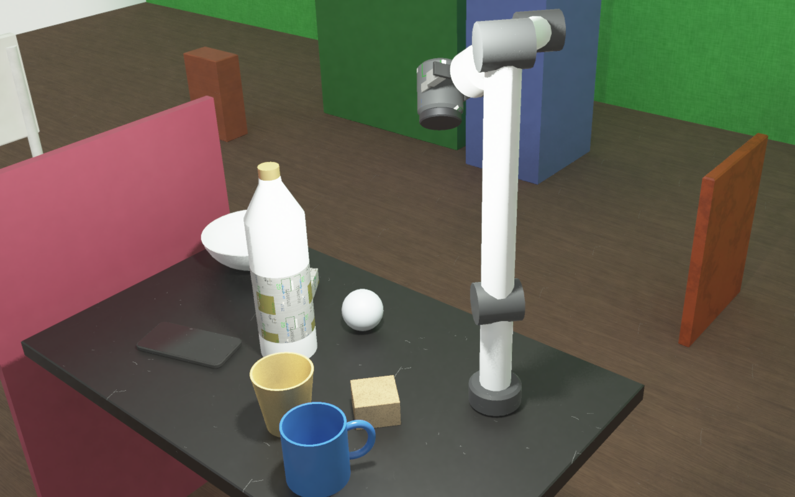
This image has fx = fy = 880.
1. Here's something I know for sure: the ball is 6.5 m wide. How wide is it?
6.5 m can't be right. It looks like about 6.5 cm.
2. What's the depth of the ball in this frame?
About 138.3 cm.
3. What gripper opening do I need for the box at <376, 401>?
About 6.4 cm.
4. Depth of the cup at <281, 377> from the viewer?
About 123.5 cm.
